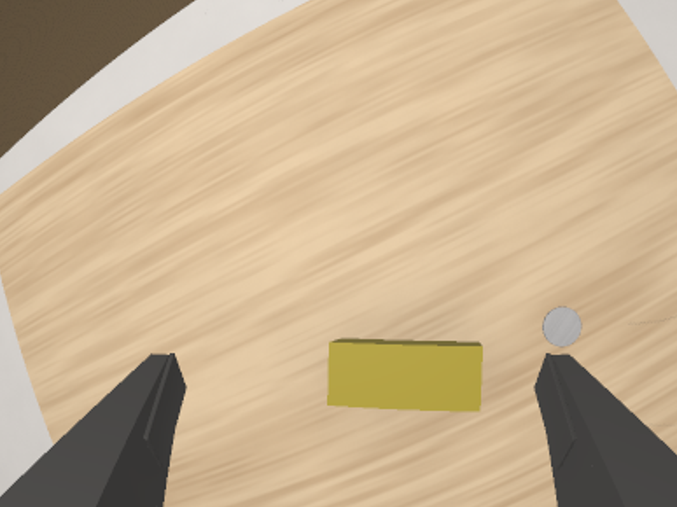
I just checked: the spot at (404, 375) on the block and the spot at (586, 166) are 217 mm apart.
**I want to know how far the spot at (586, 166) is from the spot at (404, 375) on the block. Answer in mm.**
217

